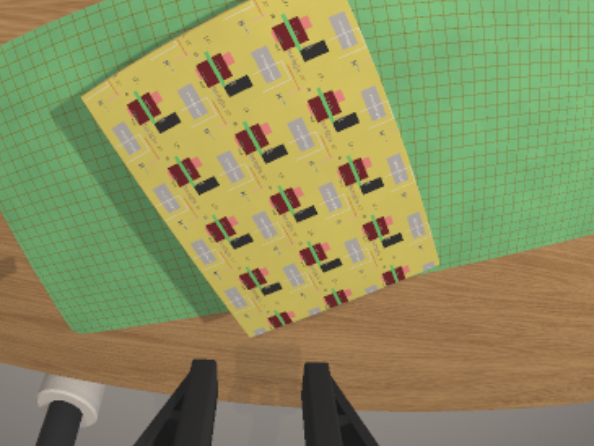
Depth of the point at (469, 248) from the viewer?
roughly 42 cm

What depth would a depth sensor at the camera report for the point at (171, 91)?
roughly 26 cm

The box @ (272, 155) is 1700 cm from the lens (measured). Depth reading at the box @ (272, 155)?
That 1700 cm doesn't fit this picture. I'd estimate 29 cm.

